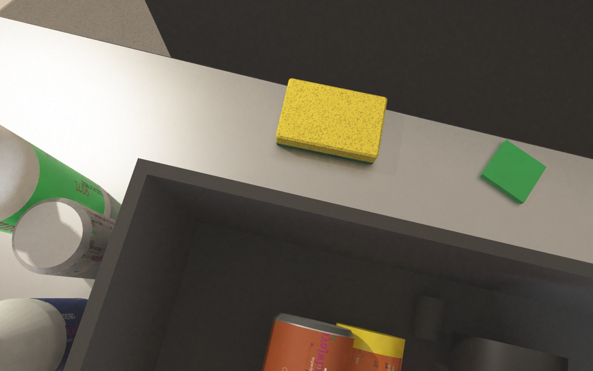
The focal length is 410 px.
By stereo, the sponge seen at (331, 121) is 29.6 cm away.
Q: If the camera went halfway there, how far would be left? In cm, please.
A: 14.8 centimetres.
